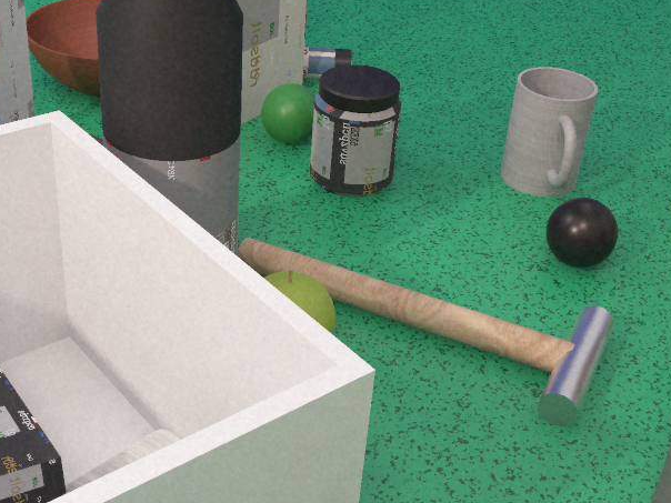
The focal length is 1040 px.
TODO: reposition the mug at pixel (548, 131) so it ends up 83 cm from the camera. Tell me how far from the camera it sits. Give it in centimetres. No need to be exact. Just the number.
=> 91
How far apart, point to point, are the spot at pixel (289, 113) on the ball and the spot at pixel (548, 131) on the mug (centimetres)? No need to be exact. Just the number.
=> 23
